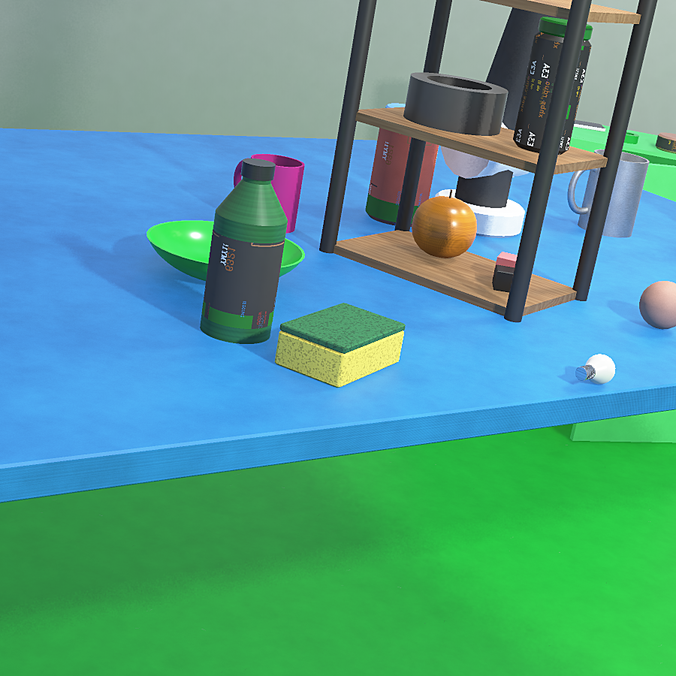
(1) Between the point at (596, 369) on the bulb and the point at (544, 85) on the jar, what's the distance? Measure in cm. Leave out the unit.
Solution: 34.1
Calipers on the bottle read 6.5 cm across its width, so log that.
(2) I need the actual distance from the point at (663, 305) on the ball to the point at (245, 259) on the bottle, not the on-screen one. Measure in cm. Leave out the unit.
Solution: 51.1
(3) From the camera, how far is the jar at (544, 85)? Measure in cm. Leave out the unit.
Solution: 138.1
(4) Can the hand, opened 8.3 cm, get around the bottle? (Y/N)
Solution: Y.
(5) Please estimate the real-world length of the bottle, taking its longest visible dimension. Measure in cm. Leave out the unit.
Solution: 16.8
